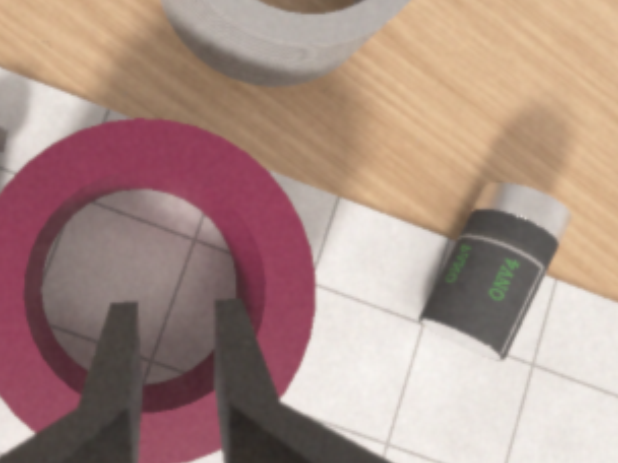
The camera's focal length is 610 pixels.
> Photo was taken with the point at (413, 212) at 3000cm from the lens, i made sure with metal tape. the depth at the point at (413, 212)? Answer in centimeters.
Roughly 27cm. The 3000cm figure must have the wrong number or unit.
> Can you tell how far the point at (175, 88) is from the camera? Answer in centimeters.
24.1cm.
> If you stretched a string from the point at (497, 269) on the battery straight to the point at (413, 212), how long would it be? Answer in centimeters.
4.3cm.
